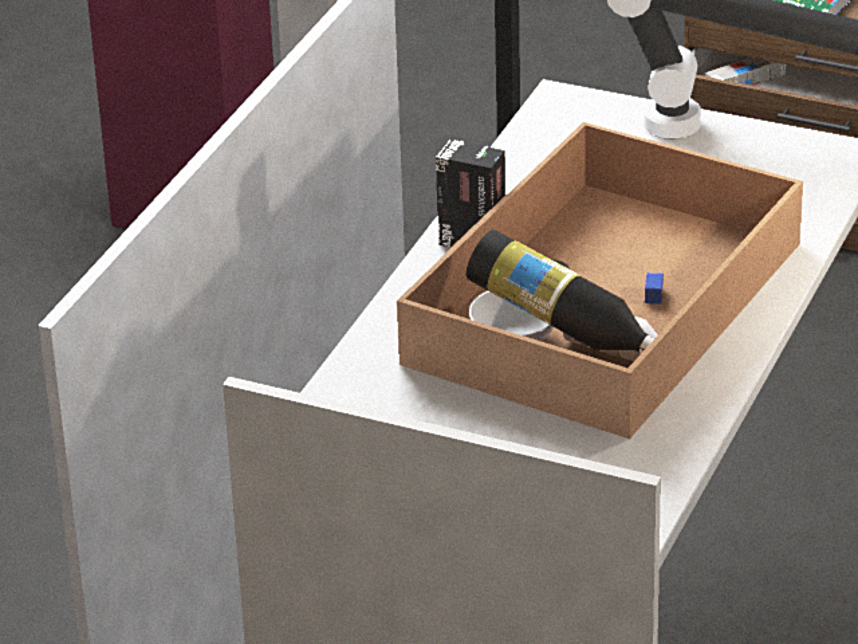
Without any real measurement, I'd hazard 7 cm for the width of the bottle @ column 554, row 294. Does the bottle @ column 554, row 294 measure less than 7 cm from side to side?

no

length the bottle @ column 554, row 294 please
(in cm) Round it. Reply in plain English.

Estimated 31 cm.

